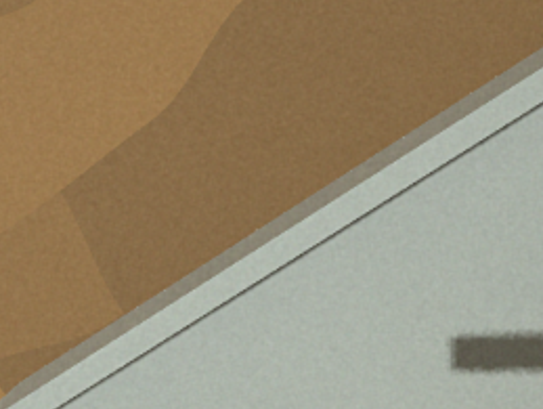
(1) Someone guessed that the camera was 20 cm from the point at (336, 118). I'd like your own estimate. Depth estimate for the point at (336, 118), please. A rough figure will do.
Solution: 23 cm
